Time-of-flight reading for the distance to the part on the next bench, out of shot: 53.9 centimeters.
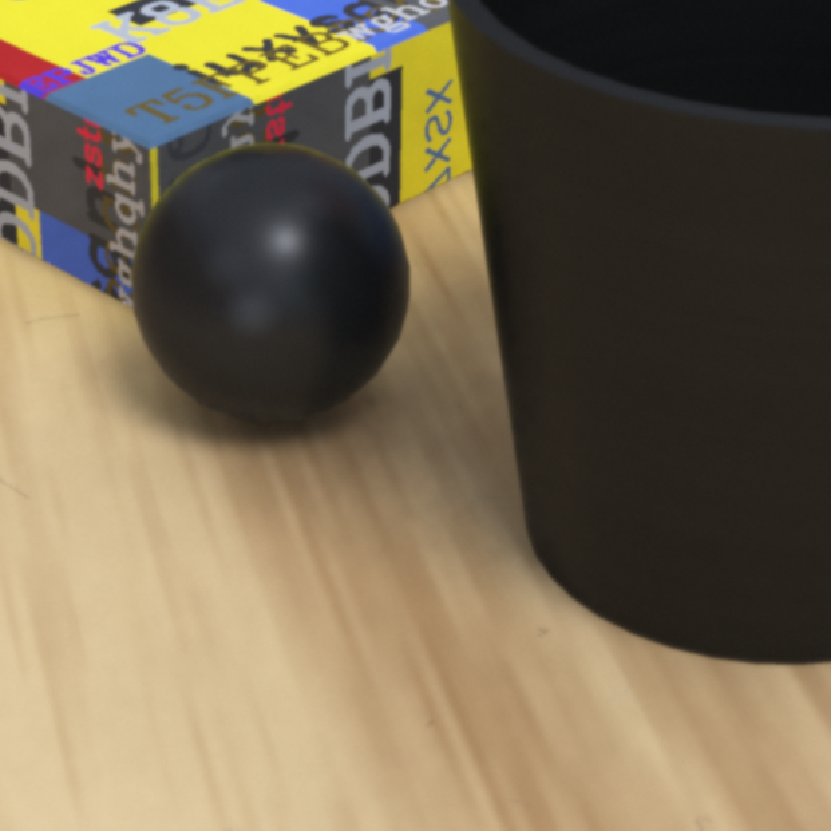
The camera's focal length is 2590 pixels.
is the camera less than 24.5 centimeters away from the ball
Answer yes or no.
no
